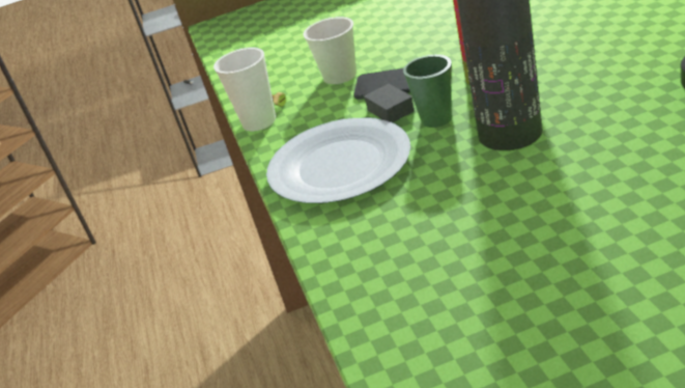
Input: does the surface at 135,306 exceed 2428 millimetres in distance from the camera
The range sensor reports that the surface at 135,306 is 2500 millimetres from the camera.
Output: Yes.
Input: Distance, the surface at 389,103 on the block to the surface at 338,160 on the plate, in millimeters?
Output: It comes to 134 millimetres.
